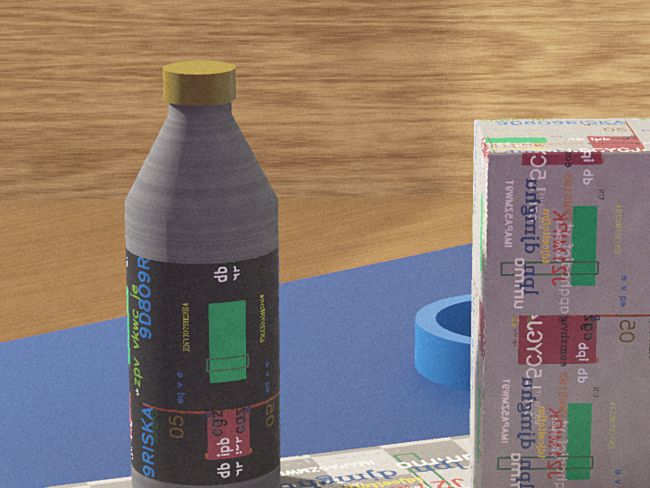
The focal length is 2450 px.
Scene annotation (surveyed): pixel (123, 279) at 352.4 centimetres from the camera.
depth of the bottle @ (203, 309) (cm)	89.1
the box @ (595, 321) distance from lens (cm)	86.9
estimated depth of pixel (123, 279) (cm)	352.4
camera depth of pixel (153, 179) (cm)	89.3
